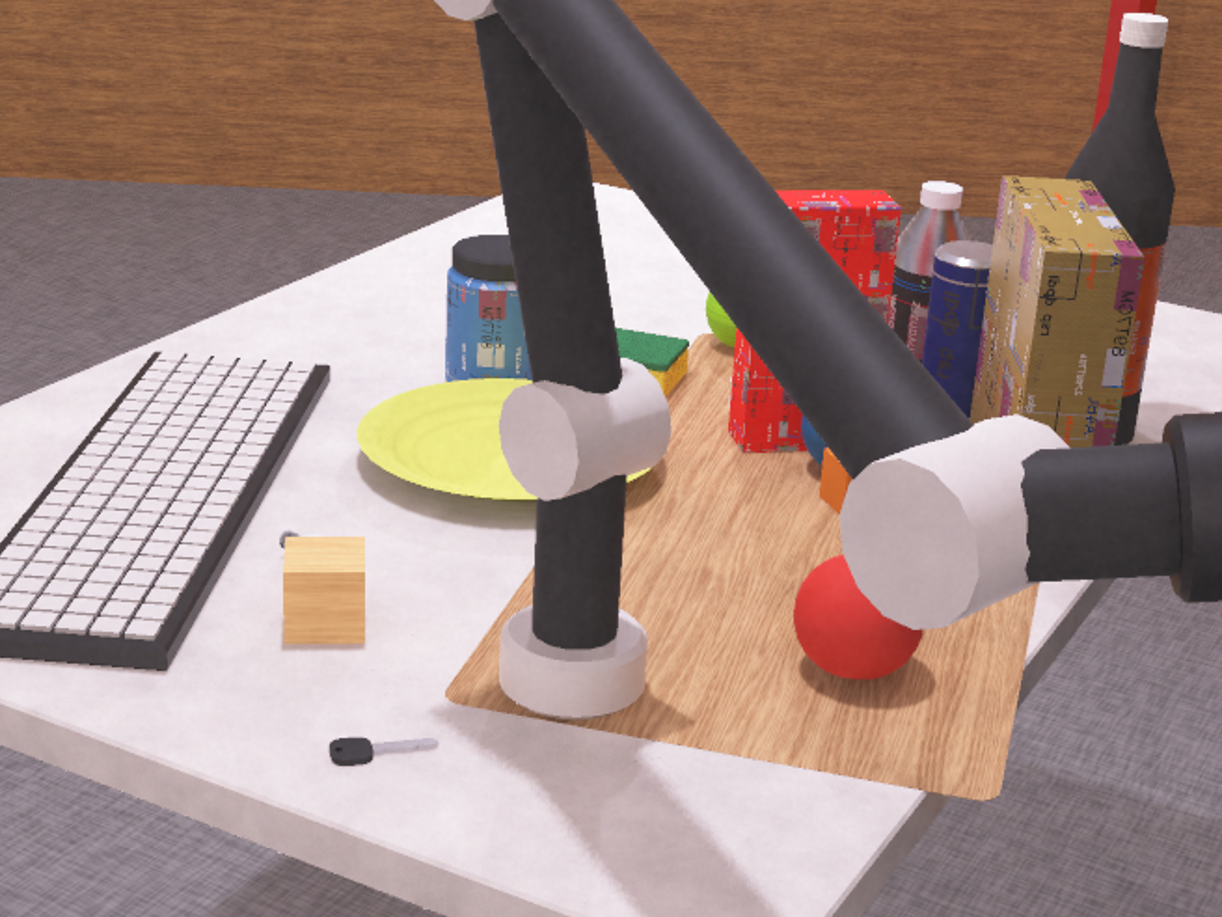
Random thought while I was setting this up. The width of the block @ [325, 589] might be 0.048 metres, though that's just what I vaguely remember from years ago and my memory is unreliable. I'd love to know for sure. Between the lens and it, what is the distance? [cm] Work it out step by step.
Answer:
True span ≈ 4.4 cm
Edges: (284, 590), (364, 590)
Span in the image = 364 - 284 = 80 px
Focal length ≈ 2080 px
Depth = focal length · true span / span in the image = 2080 · 4.4 / 80 = 114.4 cm
